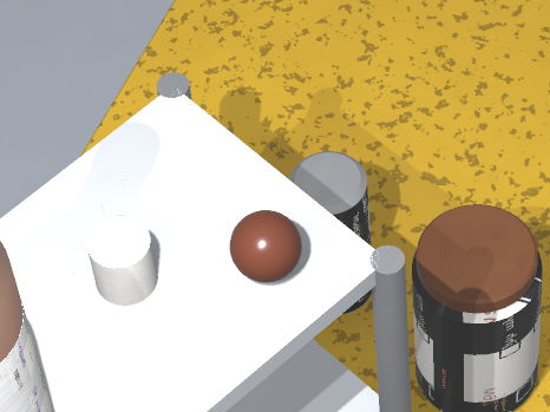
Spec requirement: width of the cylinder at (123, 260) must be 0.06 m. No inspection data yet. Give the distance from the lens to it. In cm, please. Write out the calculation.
True size ≈ 3.3 cm
Opposite edges: (92, 266), (152, 254)
Apparent size = √((152 − 92)² + (266 − 254)²) = 61 px
Focal length ≈ 2340 px
Depth = focal length × true size / apparent size = 2340 × 3.3 / 61 = 126.6 cm
